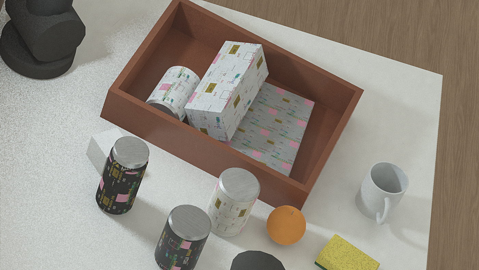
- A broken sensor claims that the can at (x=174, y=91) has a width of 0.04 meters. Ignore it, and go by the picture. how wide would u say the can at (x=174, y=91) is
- 0.06 meters
